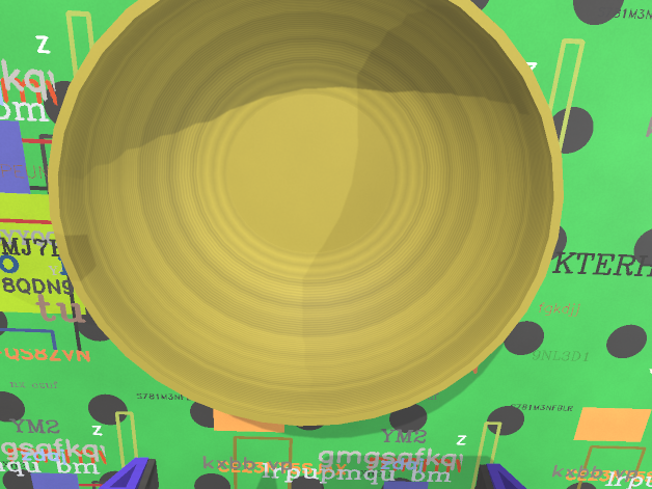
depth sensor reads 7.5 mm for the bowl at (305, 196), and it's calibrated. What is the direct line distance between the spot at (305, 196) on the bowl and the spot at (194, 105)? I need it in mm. Approximately 54 mm.
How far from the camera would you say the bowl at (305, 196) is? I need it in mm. I think there's been a mix-up: it looks like 233 mm, not 7.5 mm.
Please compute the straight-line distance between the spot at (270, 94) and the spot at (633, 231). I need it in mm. Approximately 159 mm.
